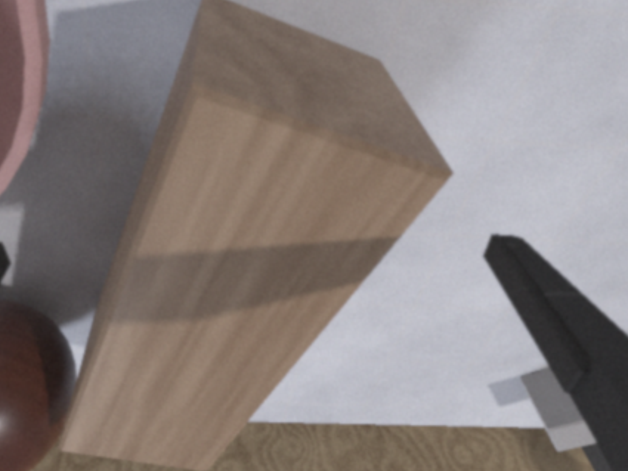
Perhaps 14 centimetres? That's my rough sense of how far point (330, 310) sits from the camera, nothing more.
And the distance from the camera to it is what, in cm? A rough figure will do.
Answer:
It's about 12 centimetres away.
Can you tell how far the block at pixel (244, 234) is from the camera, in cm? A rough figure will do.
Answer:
The camera is 10 centimetres from the block at pixel (244, 234).
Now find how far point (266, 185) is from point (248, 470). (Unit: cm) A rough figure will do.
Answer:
59 centimetres
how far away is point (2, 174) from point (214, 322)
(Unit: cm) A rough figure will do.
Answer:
approx 6 centimetres
